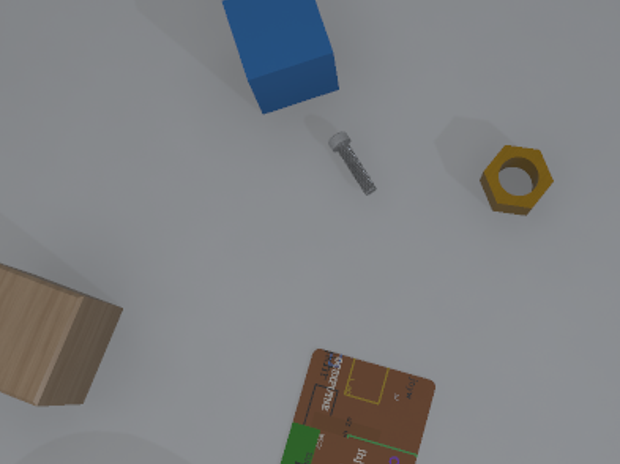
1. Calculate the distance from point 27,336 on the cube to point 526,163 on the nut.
around 21 cm
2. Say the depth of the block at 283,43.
around 29.6 cm
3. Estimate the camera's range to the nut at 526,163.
around 30.3 cm
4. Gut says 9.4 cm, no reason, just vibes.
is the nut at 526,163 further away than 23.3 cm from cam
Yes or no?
yes
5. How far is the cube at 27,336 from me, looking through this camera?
around 27.3 cm
